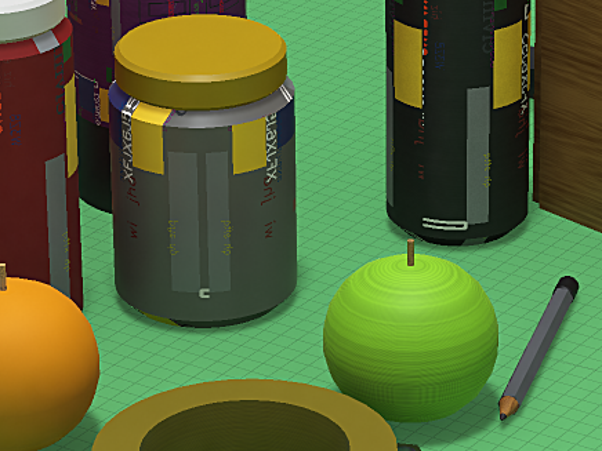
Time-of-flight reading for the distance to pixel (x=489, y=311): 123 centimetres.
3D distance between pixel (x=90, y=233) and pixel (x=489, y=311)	21 centimetres
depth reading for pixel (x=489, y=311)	123 centimetres
